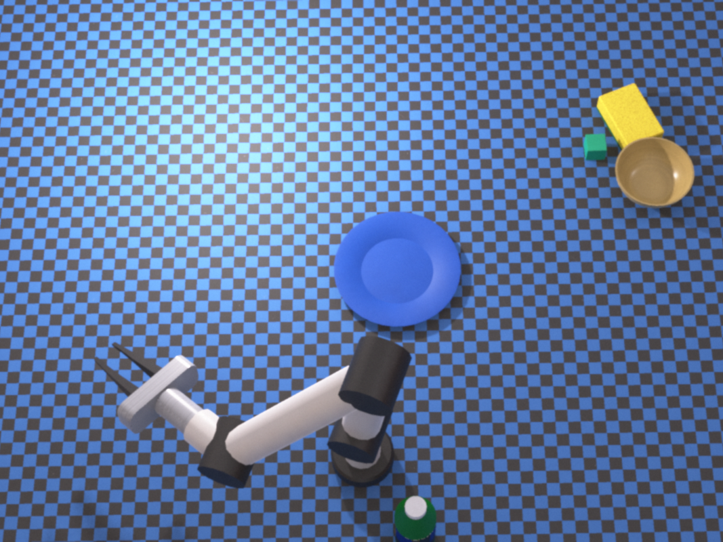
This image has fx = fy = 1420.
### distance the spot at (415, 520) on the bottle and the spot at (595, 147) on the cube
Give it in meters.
around 0.75 m

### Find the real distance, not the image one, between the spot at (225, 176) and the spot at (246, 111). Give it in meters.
around 0.13 m

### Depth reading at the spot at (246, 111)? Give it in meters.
around 2.46 m

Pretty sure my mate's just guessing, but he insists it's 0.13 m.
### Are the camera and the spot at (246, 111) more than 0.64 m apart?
yes

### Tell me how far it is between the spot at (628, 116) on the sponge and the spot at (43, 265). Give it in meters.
around 1.01 m

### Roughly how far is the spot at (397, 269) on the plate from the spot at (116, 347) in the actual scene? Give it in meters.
around 0.47 m

